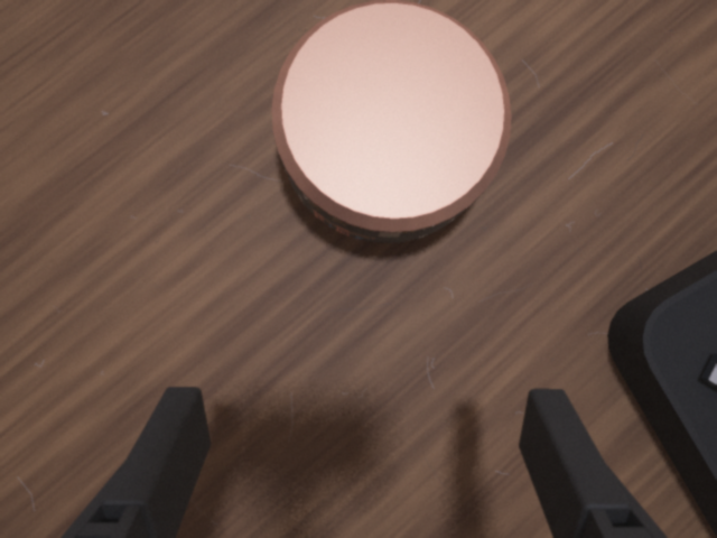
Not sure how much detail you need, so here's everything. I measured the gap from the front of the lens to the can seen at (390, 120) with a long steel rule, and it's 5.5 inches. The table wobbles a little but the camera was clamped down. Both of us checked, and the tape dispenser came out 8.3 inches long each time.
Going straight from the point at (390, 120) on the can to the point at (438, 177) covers 0.9 inches.
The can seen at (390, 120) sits 5.5 inches from the camera.
